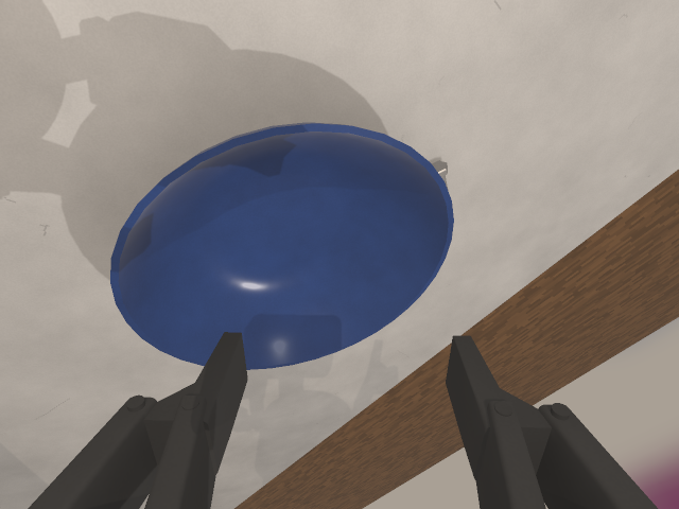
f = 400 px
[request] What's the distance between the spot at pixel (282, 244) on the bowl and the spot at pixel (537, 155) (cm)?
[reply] 16.5
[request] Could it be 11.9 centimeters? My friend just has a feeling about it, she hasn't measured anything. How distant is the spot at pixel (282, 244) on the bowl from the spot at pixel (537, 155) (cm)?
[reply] 16.5
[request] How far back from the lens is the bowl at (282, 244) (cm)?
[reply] 23.3
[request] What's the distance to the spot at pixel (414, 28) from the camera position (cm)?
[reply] 17.2
